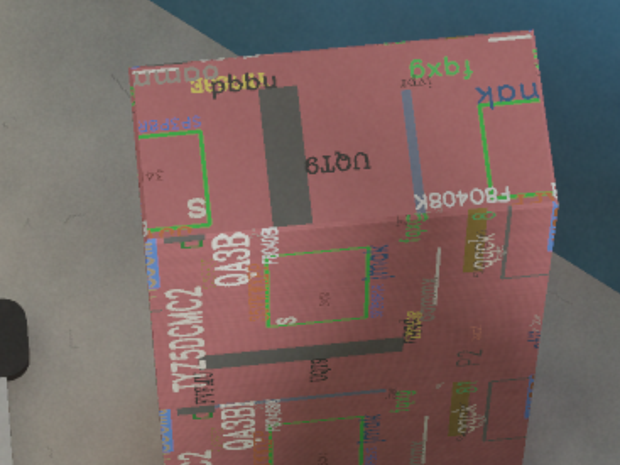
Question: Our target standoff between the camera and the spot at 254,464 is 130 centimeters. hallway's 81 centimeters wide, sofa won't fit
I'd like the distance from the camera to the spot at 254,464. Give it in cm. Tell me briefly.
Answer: Approximately 94.2 centimeters.

